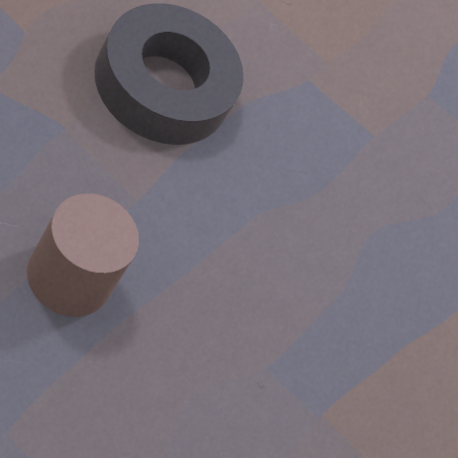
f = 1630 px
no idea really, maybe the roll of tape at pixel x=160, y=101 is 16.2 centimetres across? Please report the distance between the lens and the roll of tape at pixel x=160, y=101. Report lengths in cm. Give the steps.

Actual size ≈ 6.3 cm
Edge pixels: (107, 37), (229, 110)
Size in pixels = sqrt((229 - 107)^2 + (110 - 37)^2) = 142 px
Depth = focal length * actual size / size in pixels = 1630 * 6.3 / 142 = 72.3 cm
